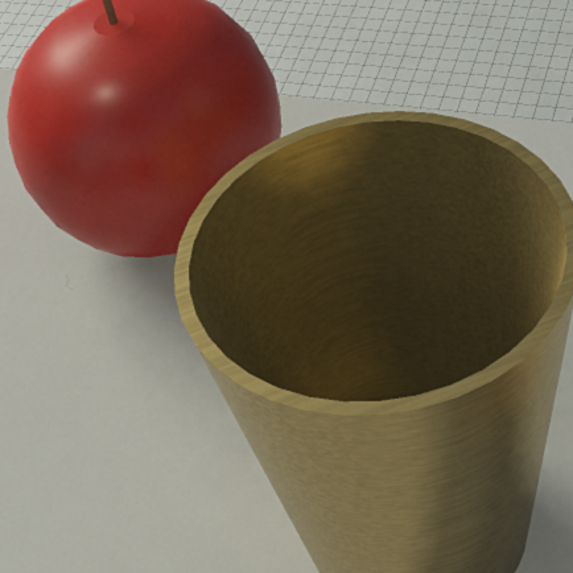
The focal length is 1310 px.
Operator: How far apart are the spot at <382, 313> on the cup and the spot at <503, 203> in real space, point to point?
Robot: About 2 in.
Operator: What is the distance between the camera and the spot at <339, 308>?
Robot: Around 12.6 in.
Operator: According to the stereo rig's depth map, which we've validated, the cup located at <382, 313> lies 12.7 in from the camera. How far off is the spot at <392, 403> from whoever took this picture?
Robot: The camera is 9.3 in from the spot at <392, 403>.
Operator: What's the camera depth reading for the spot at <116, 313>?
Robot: The depth is 15.9 in.
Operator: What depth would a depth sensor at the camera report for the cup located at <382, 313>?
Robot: Depth: 12.7 in.
